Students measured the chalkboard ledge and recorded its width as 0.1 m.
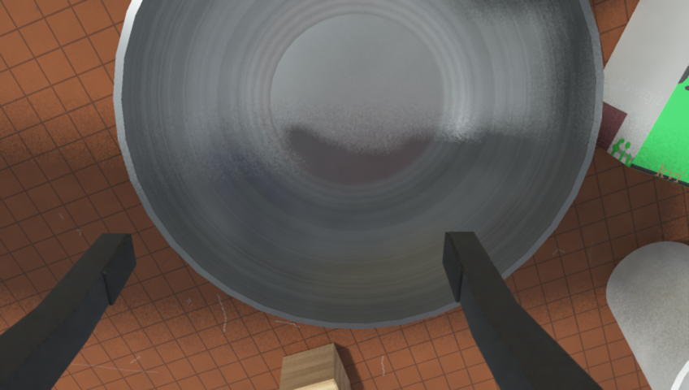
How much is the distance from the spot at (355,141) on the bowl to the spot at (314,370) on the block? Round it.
~0.13 m
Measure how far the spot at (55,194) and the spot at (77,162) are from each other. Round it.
~0.02 m
